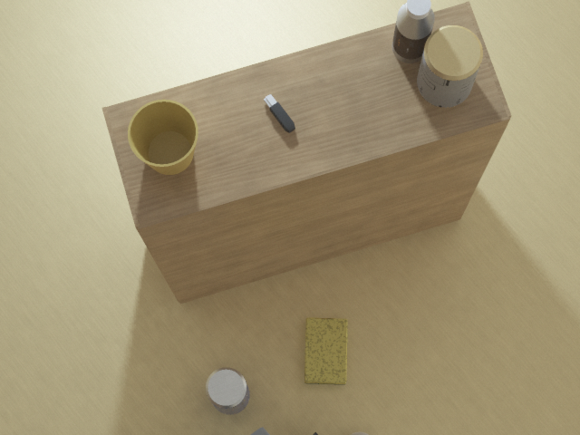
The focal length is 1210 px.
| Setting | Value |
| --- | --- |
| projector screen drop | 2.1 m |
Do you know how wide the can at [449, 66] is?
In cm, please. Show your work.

Depth ~ 151.1 cm
Edge pixels: (421, 59), (476, 73)
Size in the image = sqrt((476 - 421)**2 + (73 - 59)**2) = 57 px
Physical size = depth * size in the image / focal length = 151.1 * 57 / 1210 = 7.1 cm
